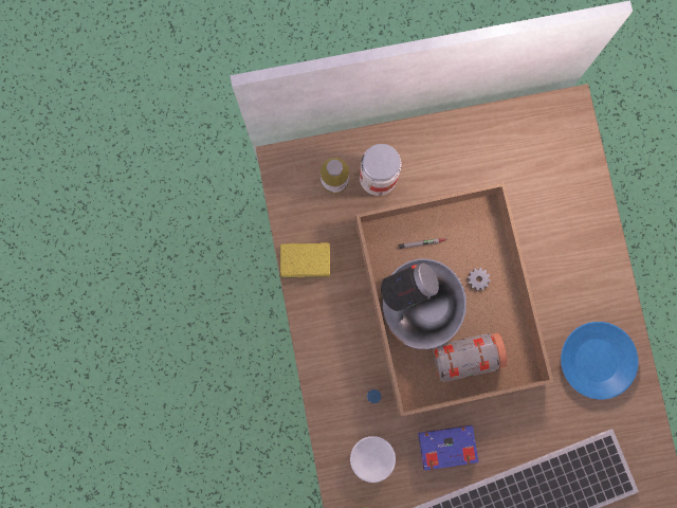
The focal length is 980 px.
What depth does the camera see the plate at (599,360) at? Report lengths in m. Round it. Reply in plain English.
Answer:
Looks like 2 meters.
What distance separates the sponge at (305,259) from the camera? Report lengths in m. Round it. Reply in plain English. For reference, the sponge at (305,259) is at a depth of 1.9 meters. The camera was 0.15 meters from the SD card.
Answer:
From what you told me, 1.9 meters.
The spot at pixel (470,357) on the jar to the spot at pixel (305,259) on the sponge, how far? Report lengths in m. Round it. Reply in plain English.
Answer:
Straight line: 0.4 meters.
